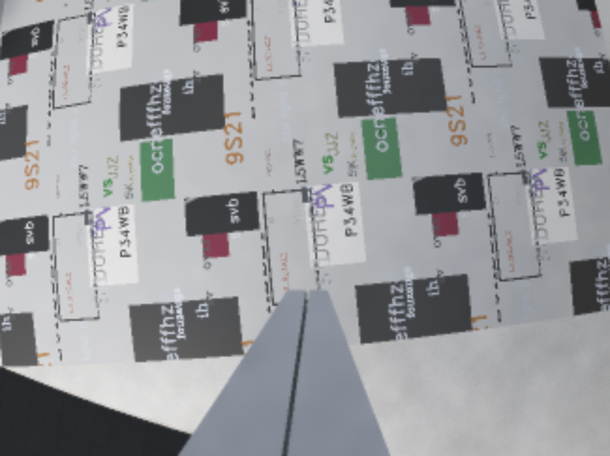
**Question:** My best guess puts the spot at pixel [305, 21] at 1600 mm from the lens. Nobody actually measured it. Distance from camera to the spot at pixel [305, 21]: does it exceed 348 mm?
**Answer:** no

